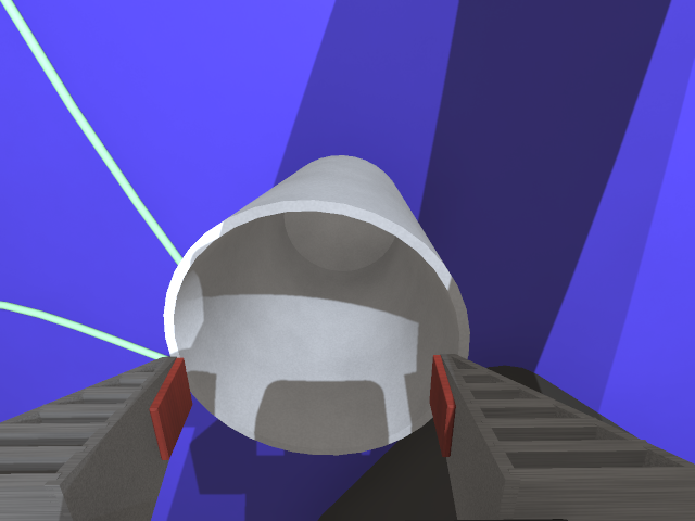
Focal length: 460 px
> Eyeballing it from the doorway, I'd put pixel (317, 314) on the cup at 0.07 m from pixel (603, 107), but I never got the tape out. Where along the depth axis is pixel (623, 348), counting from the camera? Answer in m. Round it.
0.26
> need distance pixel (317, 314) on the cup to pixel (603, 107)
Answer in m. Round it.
0.16
